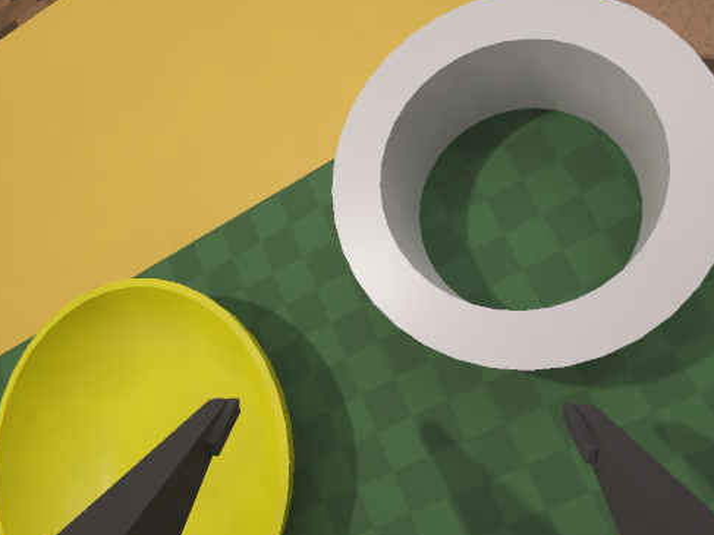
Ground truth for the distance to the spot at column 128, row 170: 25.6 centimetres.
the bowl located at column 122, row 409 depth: 23.4 centimetres
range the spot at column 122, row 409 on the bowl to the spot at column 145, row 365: 2.1 centimetres
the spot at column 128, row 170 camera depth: 25.6 centimetres
